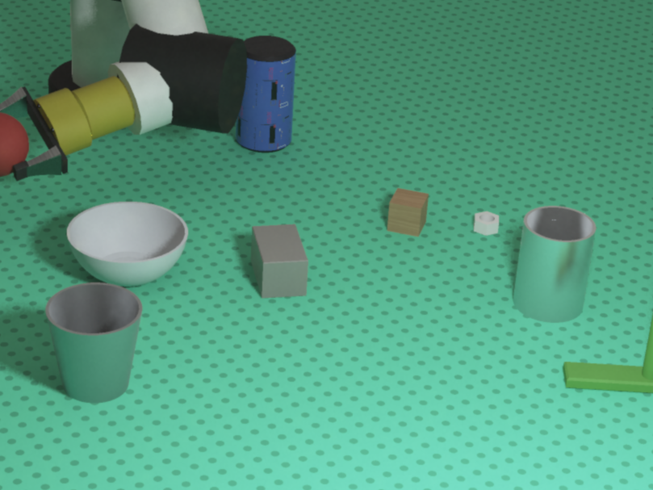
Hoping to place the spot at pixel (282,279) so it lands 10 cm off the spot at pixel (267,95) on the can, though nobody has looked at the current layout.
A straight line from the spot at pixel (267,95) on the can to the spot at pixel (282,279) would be 31 cm long.
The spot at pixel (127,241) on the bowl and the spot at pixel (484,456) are 47 cm apart.
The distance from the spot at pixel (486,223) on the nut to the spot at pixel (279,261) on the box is 26 cm.
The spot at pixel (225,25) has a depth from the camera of 223 cm.
